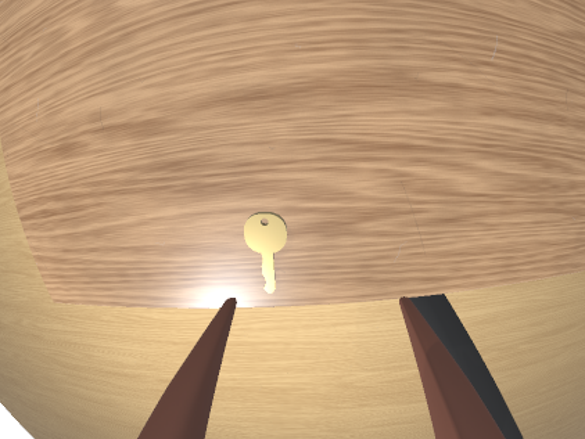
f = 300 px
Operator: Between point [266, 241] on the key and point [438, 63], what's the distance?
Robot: about 12.2 cm
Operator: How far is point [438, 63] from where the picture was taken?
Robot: about 11.7 cm
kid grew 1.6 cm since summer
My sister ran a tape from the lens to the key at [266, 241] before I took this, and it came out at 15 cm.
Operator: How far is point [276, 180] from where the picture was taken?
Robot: about 14.2 cm
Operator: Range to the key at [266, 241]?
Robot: 15 cm
